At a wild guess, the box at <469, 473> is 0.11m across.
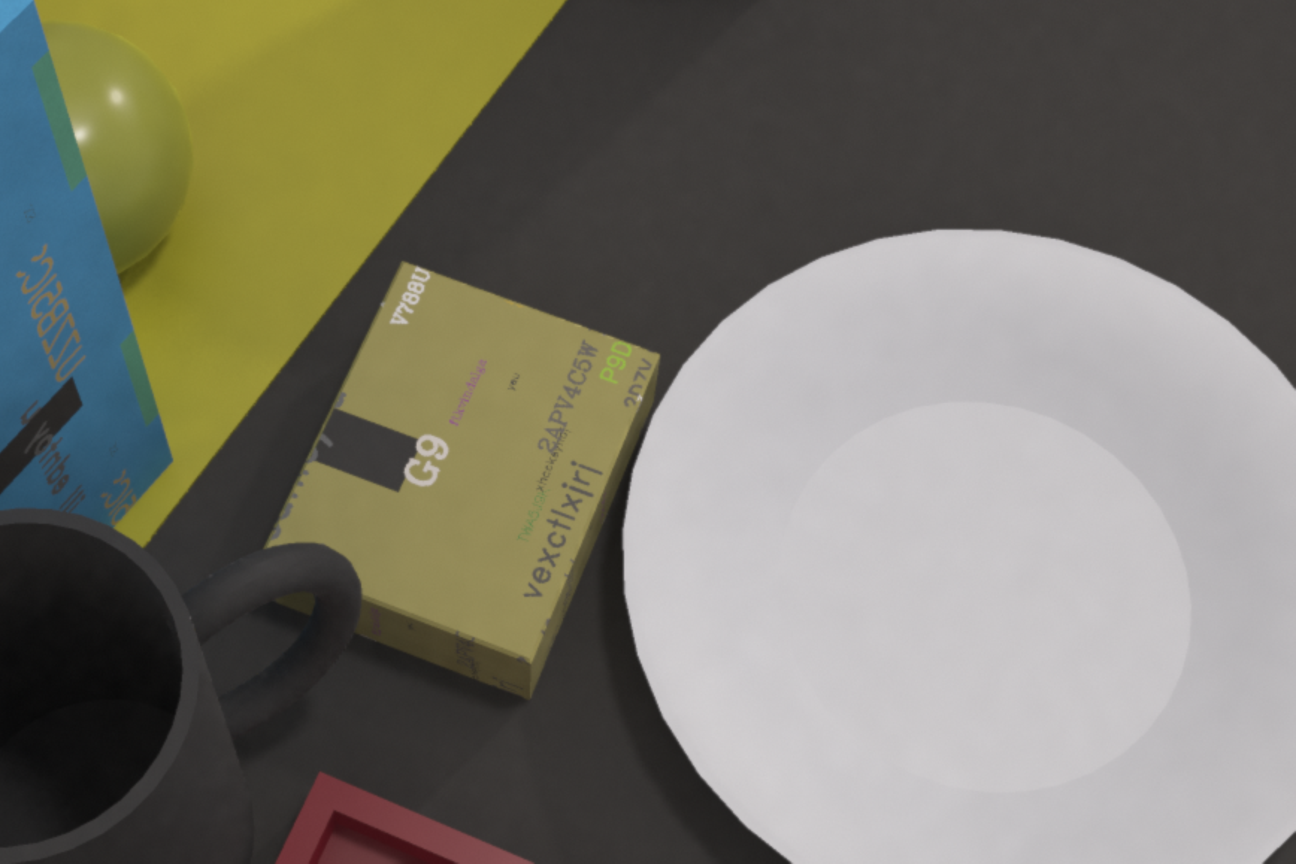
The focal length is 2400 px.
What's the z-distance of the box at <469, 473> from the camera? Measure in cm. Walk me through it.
Real size ≈ 6.7 cm
Edges: (327, 419), (598, 531)
Size in the image = sqrt((598 - 327)^2 + (531 - 419)^2) = 293 px
Depth = focal length * real size / size in the image = 2400 * 6.7 / 293 = 54.9 cm
